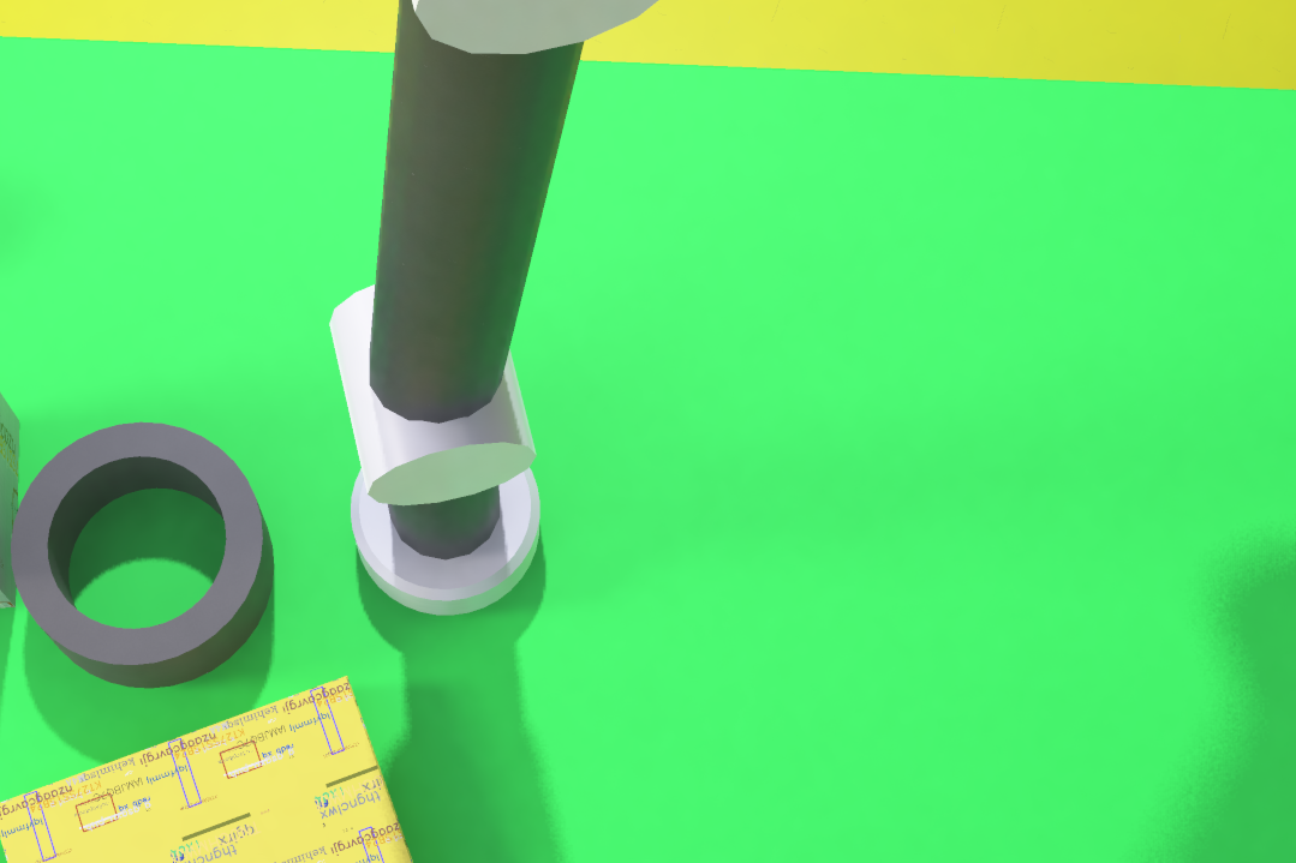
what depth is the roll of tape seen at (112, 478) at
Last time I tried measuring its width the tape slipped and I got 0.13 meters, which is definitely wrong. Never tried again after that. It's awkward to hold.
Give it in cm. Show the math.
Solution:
Physical span ≈ 10.5 cm
Edges: (31, 611), (255, 499)
Span in the image = √((255 − 31)² + (611 − 499)²) = 250 px
Focal length ≈ 2250 px
Depth = focal length × physical span ÷ span in the image = 2250 × 10.5 ÷ 250 = 94.5 cm
